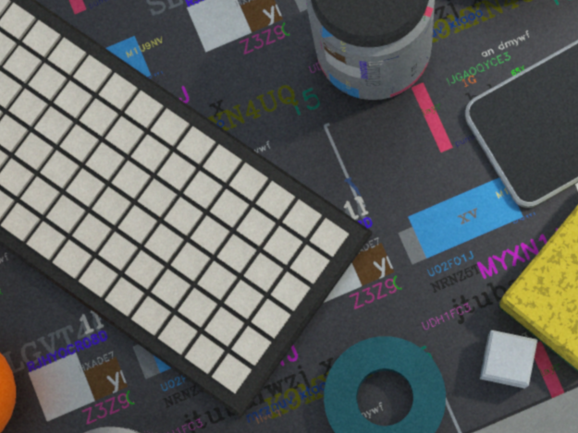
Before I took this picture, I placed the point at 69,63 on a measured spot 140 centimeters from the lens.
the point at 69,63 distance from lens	140 centimeters.
